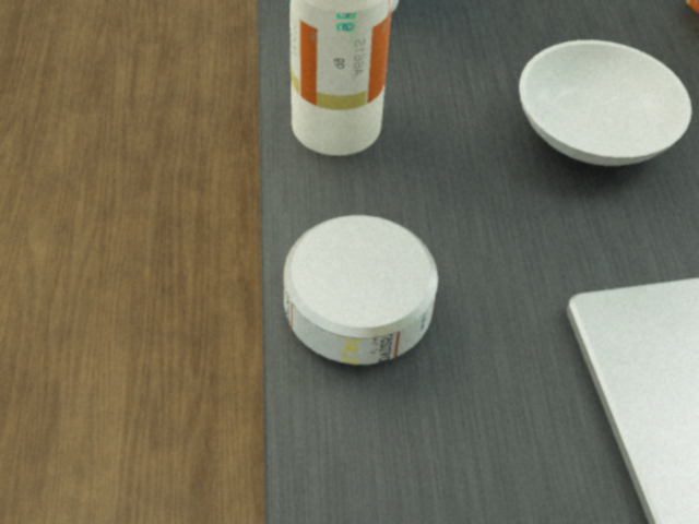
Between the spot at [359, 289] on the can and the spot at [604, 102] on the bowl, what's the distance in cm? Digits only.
25.8

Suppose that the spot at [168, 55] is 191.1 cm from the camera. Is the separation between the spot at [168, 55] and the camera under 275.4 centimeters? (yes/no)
Yes.

